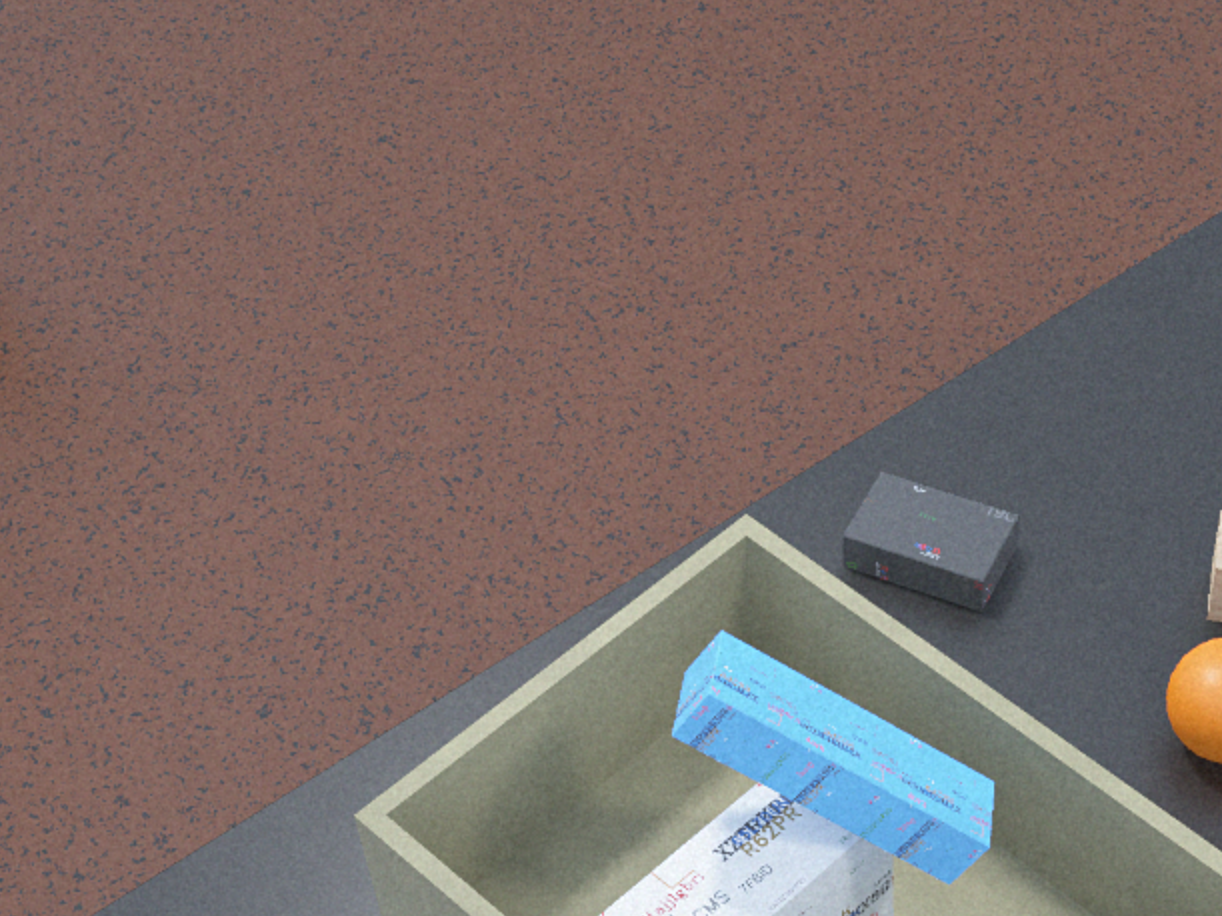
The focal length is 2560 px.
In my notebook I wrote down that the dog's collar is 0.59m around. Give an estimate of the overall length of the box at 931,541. 0.1m, roughly.
